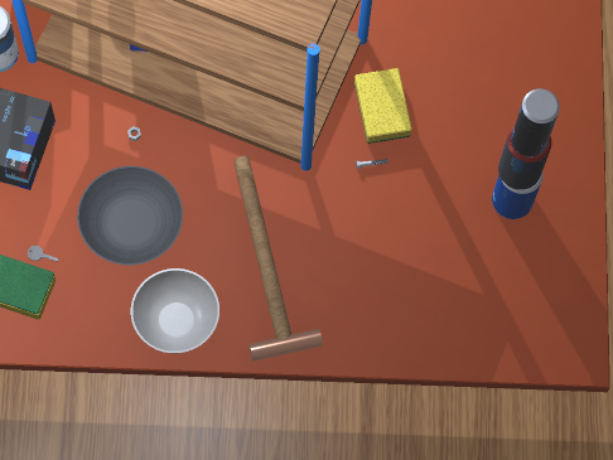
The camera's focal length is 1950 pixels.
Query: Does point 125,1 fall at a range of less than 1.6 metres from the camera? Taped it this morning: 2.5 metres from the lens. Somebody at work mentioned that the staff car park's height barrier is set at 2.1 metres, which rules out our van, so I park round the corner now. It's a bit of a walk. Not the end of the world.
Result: No.
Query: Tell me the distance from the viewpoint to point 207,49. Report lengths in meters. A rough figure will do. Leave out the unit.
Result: 2.5
